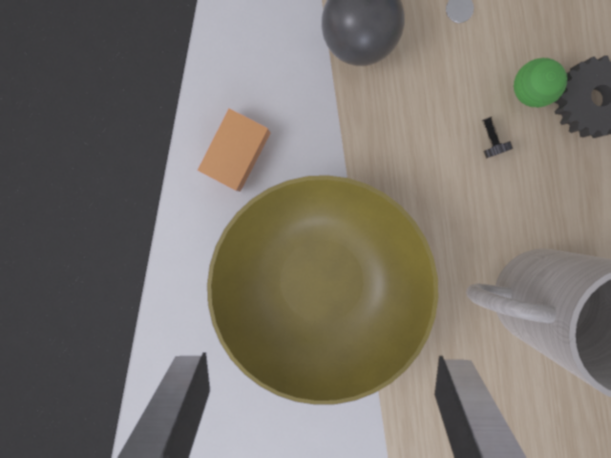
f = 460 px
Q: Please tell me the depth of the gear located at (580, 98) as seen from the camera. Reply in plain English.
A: The depth is 328 millimetres.
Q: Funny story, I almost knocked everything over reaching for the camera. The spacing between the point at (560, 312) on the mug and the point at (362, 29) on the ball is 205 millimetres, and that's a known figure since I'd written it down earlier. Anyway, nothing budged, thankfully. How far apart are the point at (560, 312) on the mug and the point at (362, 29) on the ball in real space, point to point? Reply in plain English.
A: I'll go with the given 205 millimetres.
